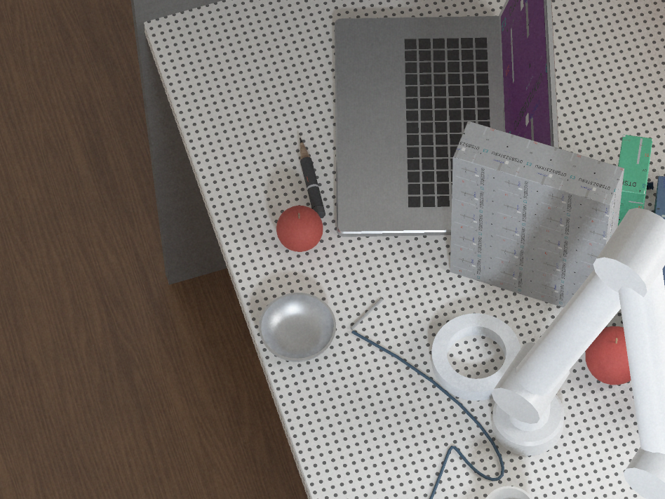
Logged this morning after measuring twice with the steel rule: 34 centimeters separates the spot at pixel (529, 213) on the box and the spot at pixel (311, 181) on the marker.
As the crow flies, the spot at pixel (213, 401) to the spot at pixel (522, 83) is 85 centimeters.
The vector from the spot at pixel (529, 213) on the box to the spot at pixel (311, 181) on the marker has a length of 34 centimeters.
